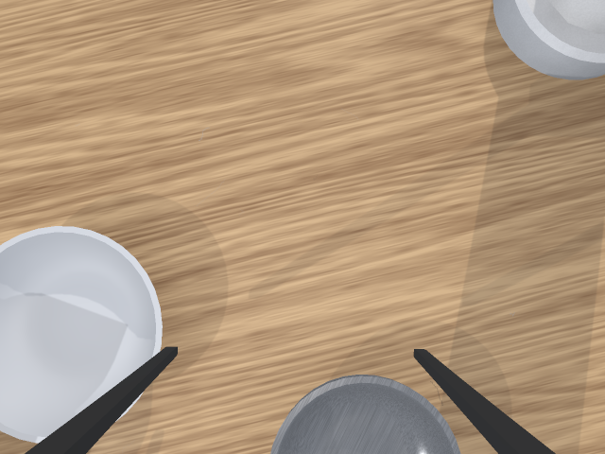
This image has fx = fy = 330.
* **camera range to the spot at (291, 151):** 18 cm
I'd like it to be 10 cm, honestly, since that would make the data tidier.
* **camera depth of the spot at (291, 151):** 18 cm
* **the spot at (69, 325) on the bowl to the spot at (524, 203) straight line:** 25 cm
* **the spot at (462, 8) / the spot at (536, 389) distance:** 21 cm
